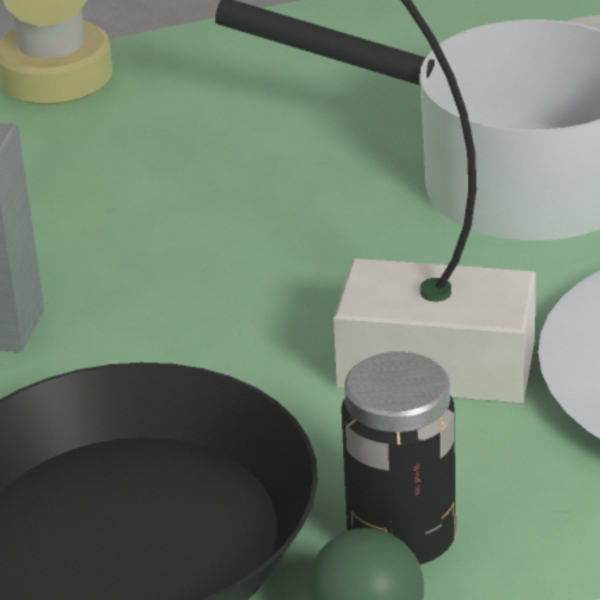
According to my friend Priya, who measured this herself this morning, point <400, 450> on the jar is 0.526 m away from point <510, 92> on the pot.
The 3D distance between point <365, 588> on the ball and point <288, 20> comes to 0.57 m.
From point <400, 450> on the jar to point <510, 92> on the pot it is 0.526 m.
